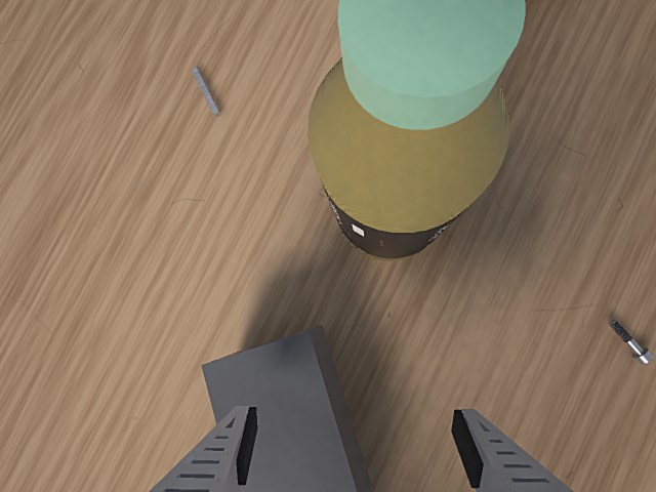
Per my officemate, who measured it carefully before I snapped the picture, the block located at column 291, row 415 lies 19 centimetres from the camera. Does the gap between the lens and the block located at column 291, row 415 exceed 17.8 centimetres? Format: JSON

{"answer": true}

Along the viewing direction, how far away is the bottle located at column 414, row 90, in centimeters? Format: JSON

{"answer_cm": 7.9}

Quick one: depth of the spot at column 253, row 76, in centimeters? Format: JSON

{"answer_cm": 27.4}

